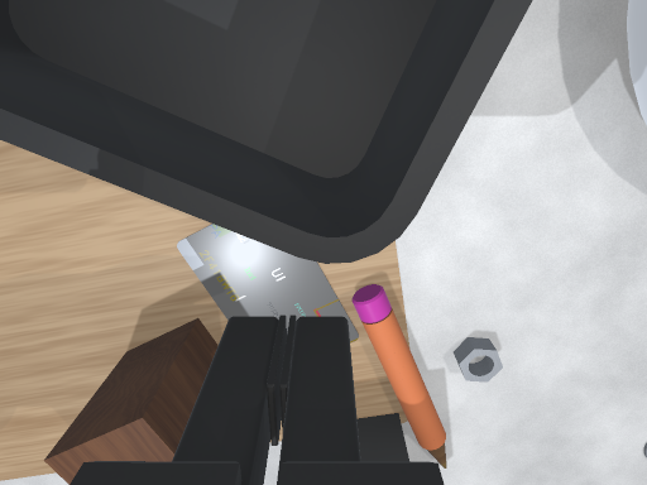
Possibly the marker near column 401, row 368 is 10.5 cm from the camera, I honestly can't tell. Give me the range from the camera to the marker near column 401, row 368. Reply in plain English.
The range from the camera to the marker near column 401, row 368 is 18.8 cm.
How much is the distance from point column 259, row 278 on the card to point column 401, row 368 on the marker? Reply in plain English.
The segment joining point column 259, row 278 on the card and point column 401, row 368 on the marker has a length of 8 cm.
